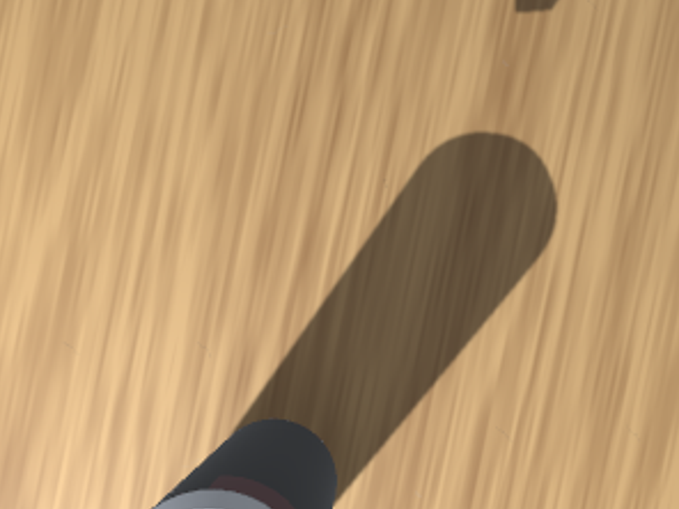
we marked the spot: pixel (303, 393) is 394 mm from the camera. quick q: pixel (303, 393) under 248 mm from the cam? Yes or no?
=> no
